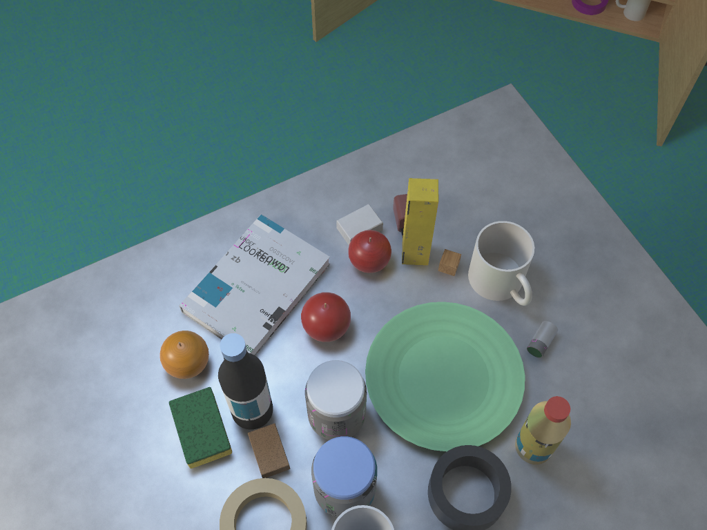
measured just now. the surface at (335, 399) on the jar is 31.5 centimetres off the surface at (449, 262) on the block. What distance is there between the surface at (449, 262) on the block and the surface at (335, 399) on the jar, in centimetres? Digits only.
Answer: 31.5
